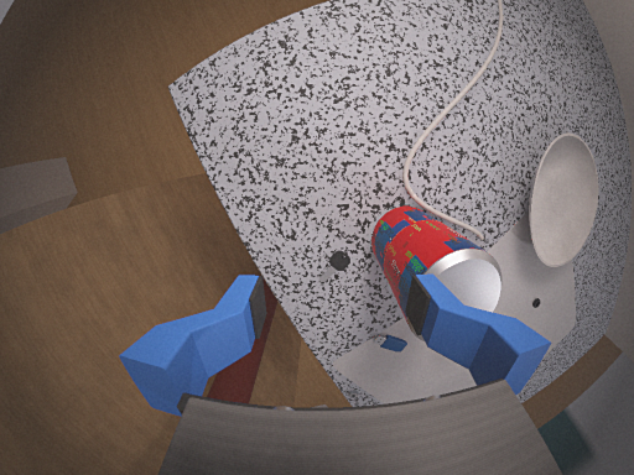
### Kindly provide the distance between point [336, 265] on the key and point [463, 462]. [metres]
0.218

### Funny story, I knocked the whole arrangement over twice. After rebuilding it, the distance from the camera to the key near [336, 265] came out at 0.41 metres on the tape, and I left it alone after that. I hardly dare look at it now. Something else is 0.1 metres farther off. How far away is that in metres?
0.51

